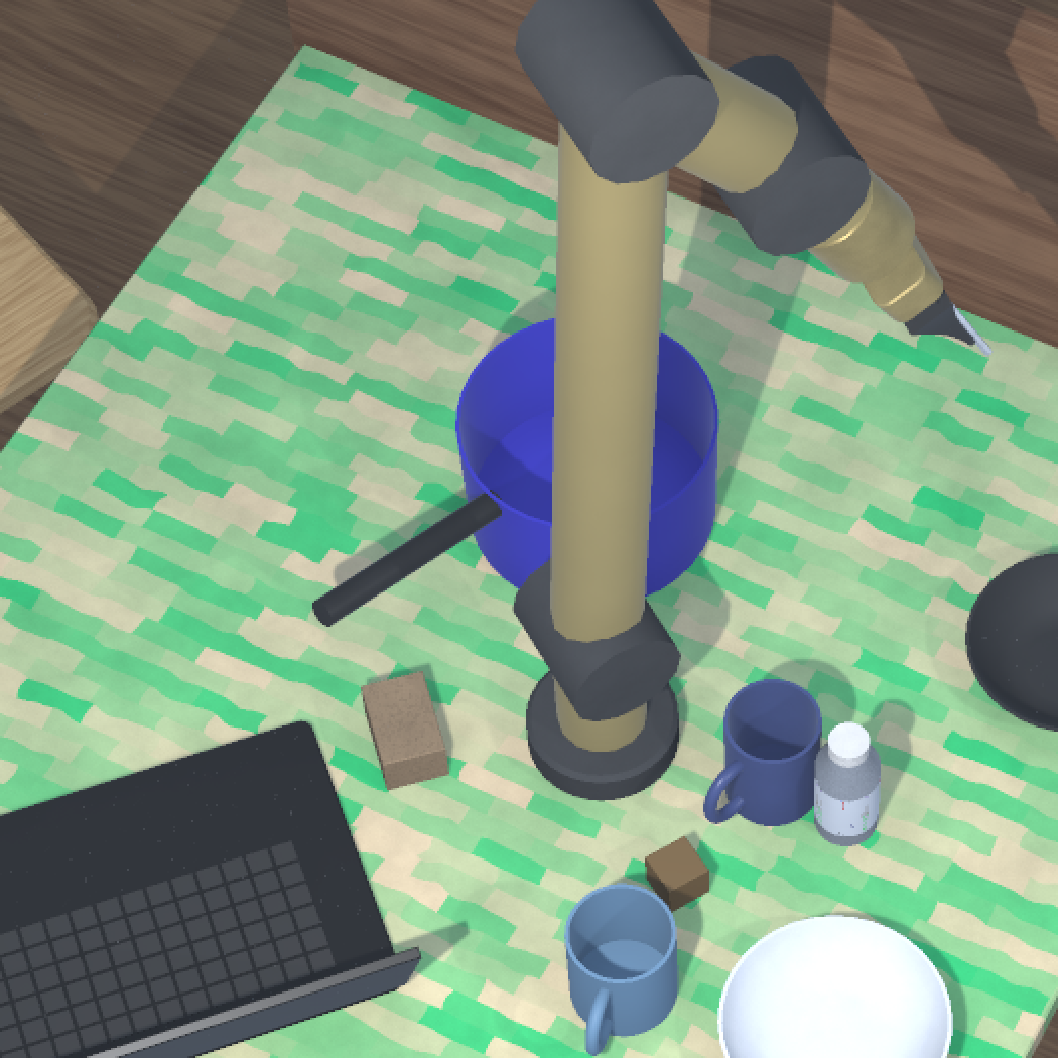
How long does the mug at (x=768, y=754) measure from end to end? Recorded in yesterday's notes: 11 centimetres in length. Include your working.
Real size = 11.0 cm (from the question)
Answer: 11.0 cm
